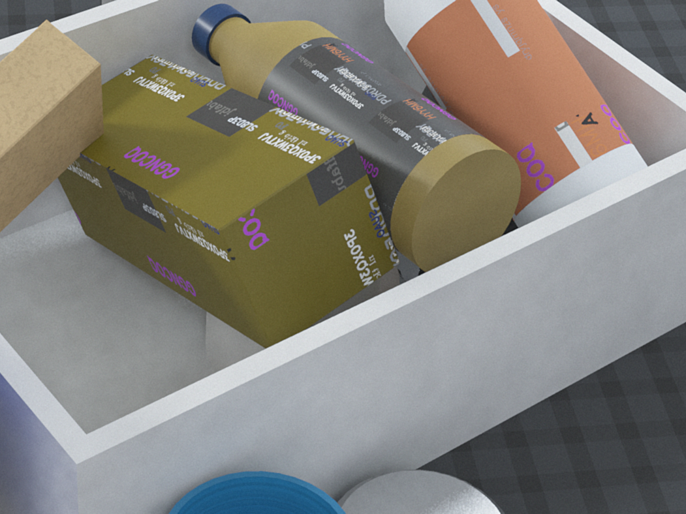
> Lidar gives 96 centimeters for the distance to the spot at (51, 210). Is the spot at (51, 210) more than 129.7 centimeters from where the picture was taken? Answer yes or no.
no
